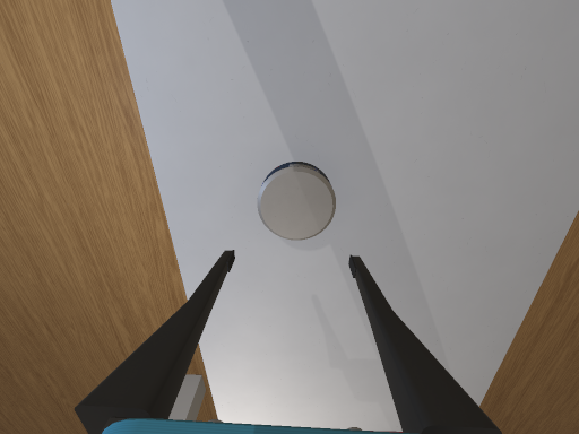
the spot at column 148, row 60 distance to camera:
9.2 in
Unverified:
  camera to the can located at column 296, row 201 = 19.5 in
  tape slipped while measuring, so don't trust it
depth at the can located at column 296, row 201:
9.8 in
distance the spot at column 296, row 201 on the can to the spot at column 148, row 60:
7.9 in
